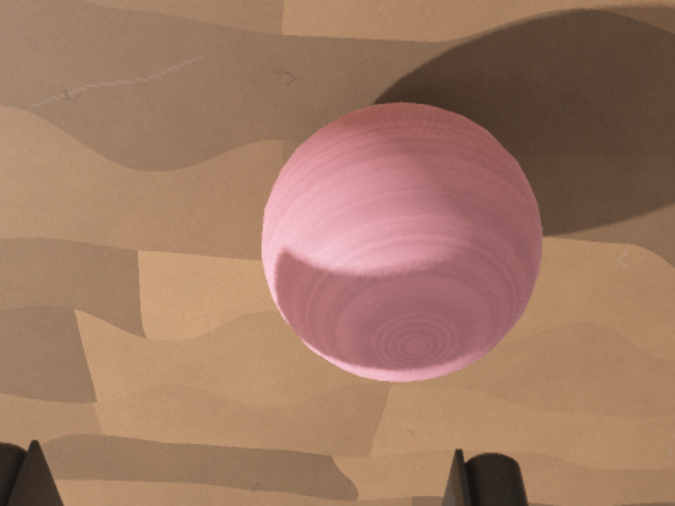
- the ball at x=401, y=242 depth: 12.3 cm
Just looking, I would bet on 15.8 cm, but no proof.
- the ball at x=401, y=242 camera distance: 12.3 cm
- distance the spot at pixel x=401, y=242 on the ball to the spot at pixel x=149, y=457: 16.4 cm
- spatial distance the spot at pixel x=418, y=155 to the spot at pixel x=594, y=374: 13.2 cm
